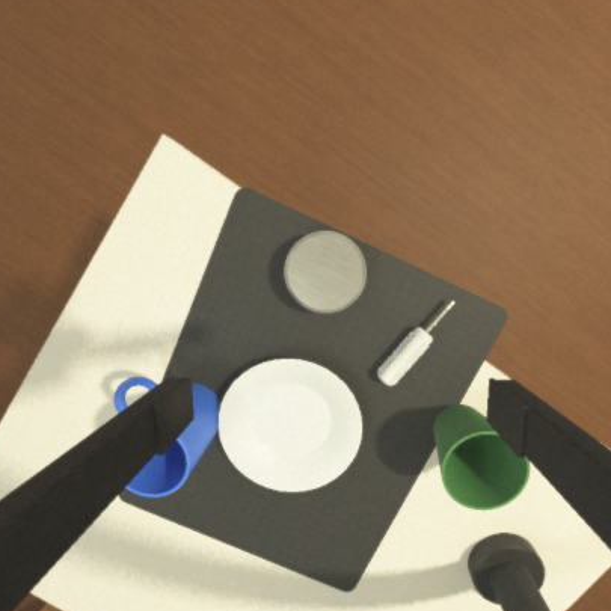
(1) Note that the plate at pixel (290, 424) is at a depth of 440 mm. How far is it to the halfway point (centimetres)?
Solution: Going by the figure you gave, it's 22 centimeters.
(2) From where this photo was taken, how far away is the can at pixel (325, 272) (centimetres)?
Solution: 37.2 centimeters.
